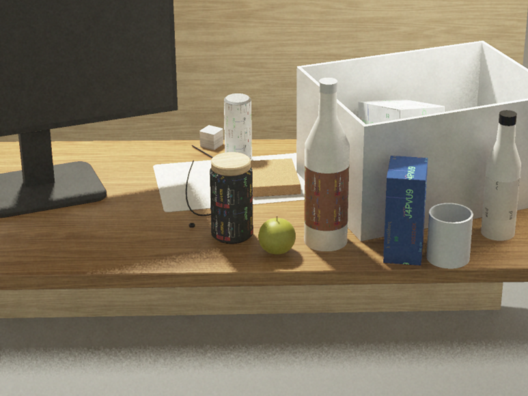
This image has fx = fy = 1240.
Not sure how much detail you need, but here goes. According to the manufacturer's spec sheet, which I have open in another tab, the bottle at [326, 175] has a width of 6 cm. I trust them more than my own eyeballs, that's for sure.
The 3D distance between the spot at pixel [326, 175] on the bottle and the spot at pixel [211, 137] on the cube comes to 40 cm.
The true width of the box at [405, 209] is 5 cm.
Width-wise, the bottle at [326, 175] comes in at 6 cm.
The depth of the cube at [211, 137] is 203 cm.
